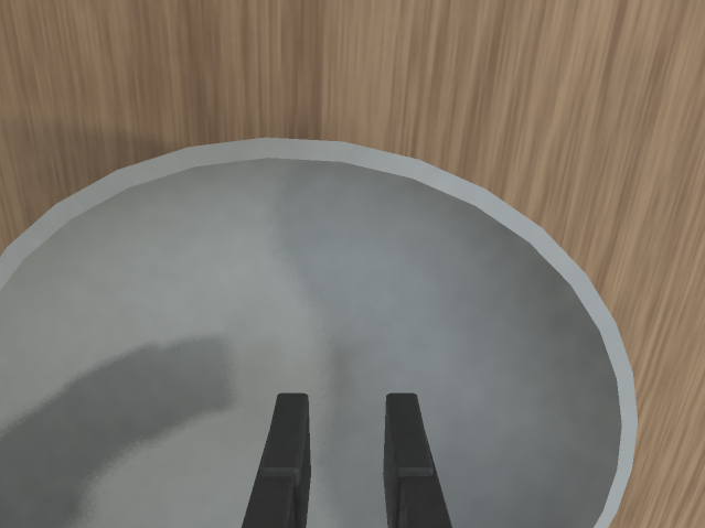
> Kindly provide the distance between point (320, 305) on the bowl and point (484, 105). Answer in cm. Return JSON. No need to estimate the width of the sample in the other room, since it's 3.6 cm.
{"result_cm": 6.5}
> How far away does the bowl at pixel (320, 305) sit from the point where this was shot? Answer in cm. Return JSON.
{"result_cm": 12.8}
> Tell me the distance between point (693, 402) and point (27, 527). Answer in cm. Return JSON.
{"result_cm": 18.2}
